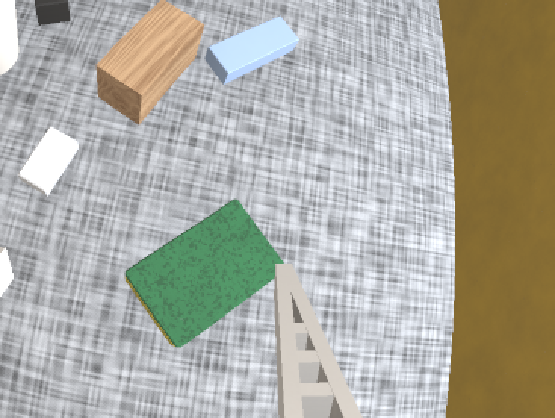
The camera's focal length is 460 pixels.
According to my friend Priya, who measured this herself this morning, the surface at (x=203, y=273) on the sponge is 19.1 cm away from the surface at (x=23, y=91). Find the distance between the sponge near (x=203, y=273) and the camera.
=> 27.6 cm
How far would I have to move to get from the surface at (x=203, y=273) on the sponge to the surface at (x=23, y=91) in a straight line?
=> 19.1 cm
